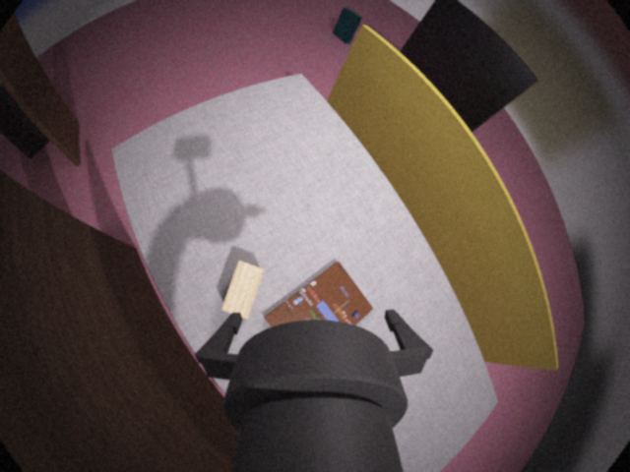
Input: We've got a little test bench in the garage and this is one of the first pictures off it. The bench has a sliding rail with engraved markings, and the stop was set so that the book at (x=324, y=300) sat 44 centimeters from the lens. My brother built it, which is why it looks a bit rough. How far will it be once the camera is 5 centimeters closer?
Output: 39 centimeters
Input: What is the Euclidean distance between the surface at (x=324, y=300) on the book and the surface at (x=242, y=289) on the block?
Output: 16.3 centimeters
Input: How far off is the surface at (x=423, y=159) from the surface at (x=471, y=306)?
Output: 58.1 centimeters
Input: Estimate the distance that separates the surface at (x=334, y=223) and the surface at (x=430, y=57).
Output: 140.8 centimeters
